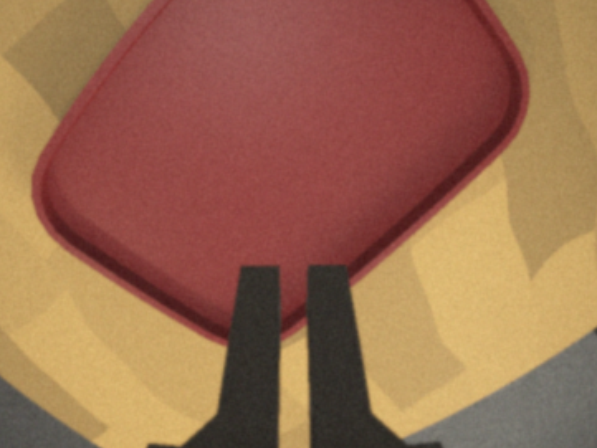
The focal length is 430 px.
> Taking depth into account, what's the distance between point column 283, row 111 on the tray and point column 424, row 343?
17.1 cm
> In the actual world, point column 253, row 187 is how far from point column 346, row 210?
4.4 cm
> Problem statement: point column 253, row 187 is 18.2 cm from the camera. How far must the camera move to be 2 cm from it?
16.2 cm
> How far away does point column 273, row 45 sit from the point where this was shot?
15.3 cm
